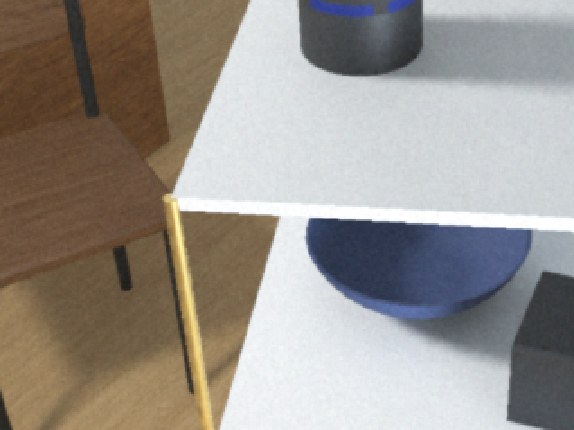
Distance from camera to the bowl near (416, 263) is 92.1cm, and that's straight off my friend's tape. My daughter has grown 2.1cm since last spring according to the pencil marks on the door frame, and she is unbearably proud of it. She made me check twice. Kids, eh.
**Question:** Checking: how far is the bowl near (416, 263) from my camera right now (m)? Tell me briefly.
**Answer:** Relative to the camera, the bowl near (416, 263) sits at a depth of 0.921 m.

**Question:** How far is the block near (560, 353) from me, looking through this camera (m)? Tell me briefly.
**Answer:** The block near (560, 353) is at a depth of 0.743 m.

